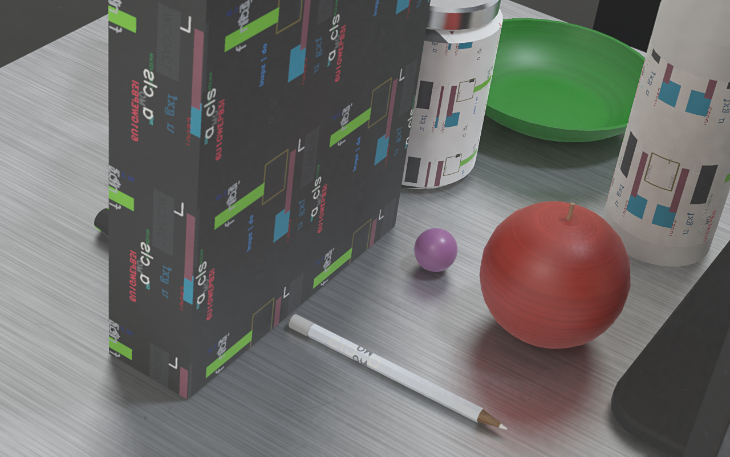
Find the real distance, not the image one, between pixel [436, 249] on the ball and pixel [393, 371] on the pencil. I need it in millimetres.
94mm
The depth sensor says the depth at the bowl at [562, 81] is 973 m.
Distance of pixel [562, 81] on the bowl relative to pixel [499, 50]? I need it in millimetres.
51mm
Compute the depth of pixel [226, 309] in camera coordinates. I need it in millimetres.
670mm
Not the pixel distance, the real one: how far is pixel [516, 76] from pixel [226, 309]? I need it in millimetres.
382mm
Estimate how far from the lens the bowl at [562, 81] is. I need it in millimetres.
973 m can't be right. It looks like about 973mm.
